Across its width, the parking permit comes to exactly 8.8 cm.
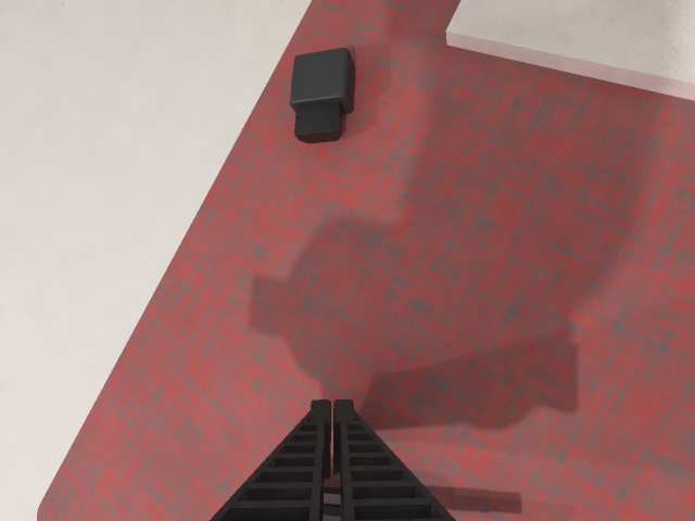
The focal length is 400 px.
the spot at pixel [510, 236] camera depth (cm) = 15
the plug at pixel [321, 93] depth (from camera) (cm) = 16.9
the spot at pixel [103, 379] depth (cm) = 19.2
